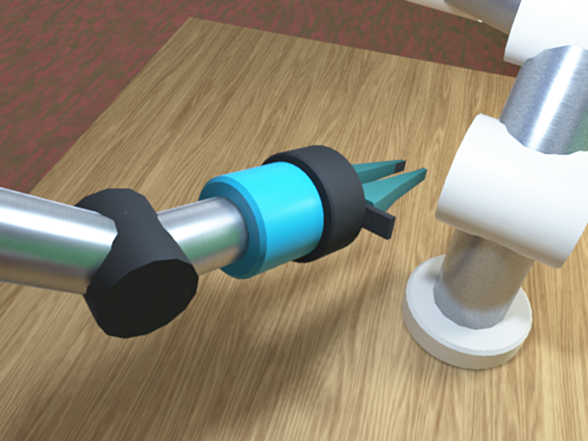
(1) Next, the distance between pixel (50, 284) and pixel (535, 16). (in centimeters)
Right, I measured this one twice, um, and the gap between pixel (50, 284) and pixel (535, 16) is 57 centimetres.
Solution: 57 centimetres
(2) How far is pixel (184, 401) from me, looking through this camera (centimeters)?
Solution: 78 centimetres
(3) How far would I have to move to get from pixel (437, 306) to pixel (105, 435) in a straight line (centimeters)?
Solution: 49.6 centimetres
